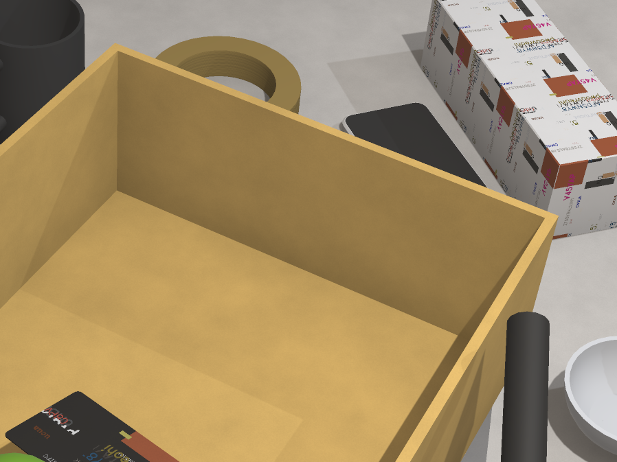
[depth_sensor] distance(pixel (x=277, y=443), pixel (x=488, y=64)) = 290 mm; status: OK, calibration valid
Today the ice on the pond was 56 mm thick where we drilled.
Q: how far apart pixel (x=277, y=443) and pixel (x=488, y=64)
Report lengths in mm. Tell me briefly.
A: Straight line: 290 mm.
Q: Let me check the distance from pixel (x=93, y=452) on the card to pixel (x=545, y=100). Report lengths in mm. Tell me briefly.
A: It comes to 355 mm.
